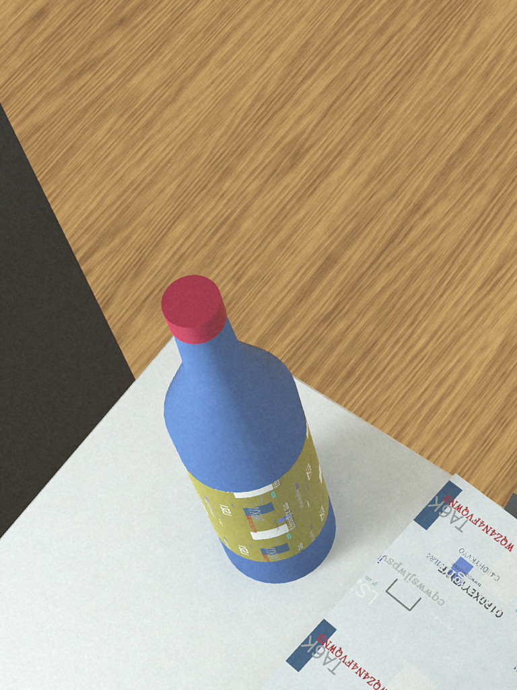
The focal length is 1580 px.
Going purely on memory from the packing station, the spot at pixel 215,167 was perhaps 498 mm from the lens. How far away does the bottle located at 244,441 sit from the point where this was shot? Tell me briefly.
It's 853 mm away.

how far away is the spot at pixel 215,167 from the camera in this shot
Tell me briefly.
The camera is 2229 mm from the spot at pixel 215,167.

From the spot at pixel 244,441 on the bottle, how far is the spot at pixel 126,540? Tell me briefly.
Somewhere around 231 mm.

